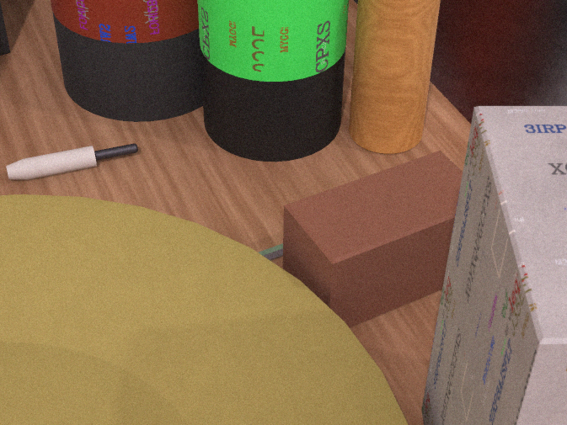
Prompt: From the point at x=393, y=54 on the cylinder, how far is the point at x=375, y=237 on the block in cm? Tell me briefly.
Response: ~9.1cm

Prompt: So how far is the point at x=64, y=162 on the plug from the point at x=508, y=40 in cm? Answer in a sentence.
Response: It comes to 134.2cm.

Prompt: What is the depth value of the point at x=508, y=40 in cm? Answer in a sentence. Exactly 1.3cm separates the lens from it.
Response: It looks closer to 163.2cm, so I'd double-check that 1.3cm.

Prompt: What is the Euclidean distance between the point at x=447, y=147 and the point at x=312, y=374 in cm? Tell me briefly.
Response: Somewhere around 15cm.

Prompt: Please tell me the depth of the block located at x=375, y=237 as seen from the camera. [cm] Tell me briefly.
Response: Roughly 32.4cm from the viewpoint.

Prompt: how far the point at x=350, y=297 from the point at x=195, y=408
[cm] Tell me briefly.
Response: approx 6.4cm

